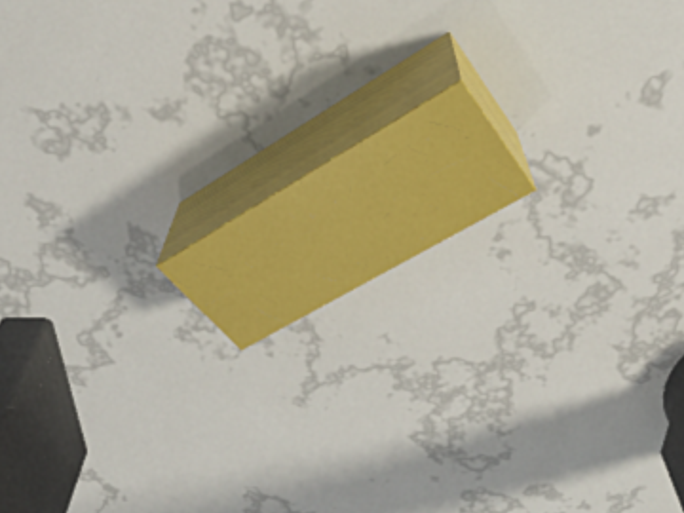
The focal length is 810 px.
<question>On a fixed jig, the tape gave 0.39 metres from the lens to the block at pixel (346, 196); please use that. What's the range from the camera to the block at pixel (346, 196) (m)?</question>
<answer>0.39</answer>
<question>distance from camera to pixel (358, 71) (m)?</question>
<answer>0.42</answer>
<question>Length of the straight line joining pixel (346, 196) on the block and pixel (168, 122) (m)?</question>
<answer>0.12</answer>
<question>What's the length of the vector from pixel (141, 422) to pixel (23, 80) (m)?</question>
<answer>0.26</answer>
